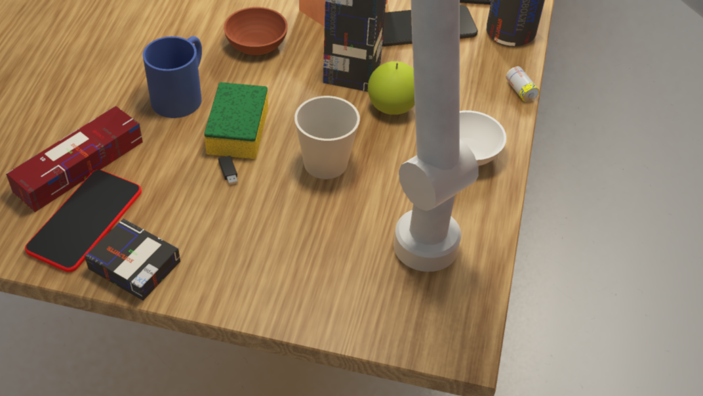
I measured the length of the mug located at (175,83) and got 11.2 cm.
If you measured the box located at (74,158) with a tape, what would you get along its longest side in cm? 18.5
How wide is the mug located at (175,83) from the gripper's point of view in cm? 7.1
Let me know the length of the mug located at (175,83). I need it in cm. 11.2
